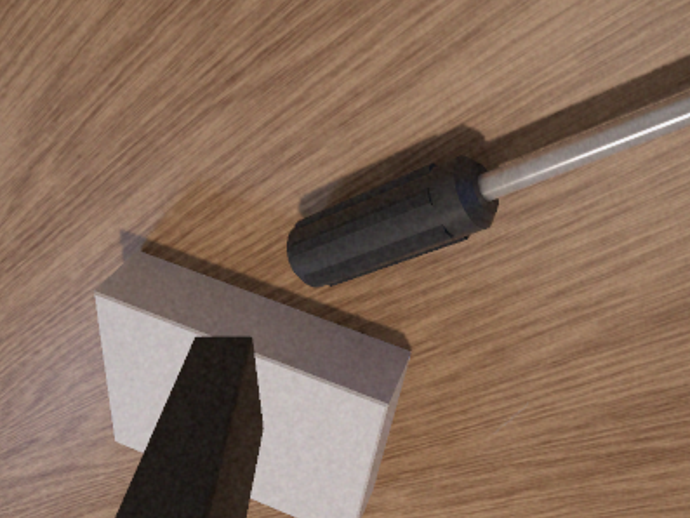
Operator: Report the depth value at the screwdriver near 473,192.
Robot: Roughly 16.1 cm.
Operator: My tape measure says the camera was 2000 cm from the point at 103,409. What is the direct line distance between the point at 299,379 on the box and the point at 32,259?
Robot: Roughly 12.5 cm.
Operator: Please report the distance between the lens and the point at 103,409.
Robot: I think there's been a mix-up: it looks like 31.3 cm, not 2000 cm.
